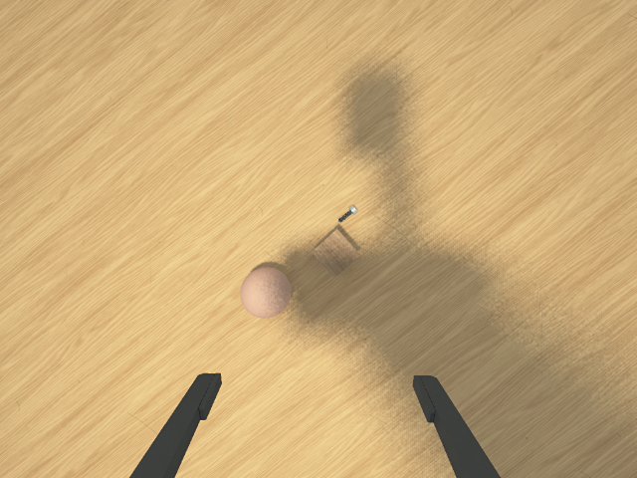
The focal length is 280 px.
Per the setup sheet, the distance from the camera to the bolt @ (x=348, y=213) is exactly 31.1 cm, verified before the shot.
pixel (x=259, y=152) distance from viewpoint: 32.2 cm
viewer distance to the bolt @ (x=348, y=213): 31.1 cm
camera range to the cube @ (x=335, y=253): 28.3 cm
